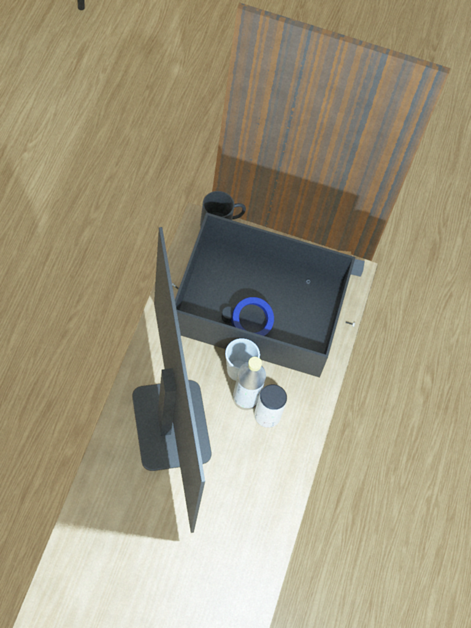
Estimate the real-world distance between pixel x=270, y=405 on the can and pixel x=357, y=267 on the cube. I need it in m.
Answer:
approx. 0.51 meters
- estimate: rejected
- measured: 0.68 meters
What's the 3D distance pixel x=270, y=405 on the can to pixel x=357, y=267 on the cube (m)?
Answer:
0.68 meters
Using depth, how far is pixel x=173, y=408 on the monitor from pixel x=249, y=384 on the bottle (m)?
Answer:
approx. 0.26 meters
